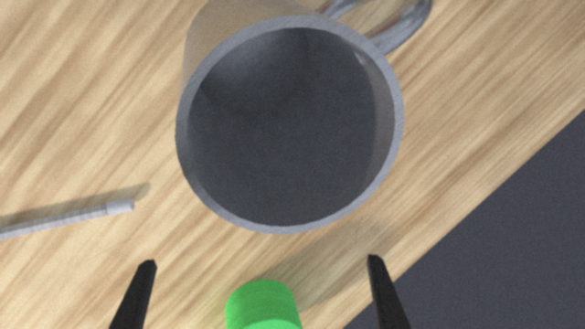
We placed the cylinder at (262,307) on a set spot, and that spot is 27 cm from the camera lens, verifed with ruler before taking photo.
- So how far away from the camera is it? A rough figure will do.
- 27 cm
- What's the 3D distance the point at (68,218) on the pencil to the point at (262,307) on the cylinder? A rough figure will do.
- Approx. 13 cm
